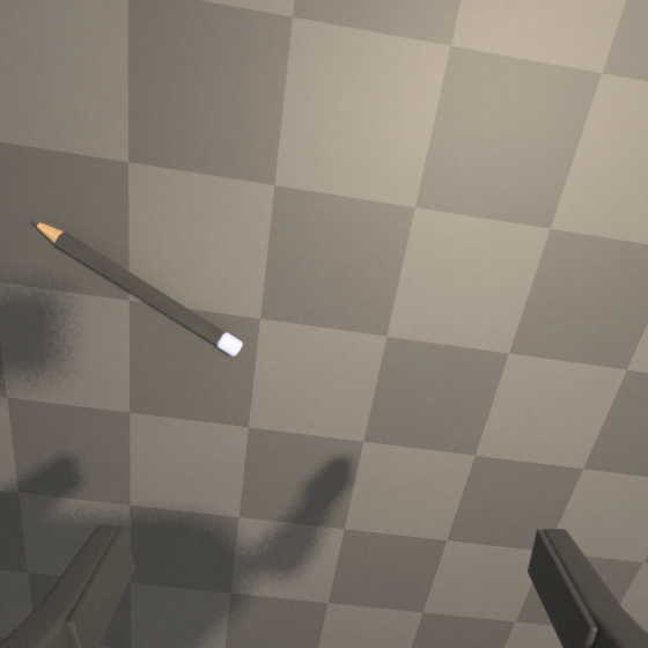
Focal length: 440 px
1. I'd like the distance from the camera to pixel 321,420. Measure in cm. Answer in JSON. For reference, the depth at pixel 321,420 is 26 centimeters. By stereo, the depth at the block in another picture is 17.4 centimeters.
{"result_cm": 26}
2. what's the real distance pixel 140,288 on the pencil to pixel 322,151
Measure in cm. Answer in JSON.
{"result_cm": 11.2}
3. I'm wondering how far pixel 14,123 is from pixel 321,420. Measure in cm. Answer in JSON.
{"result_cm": 21.2}
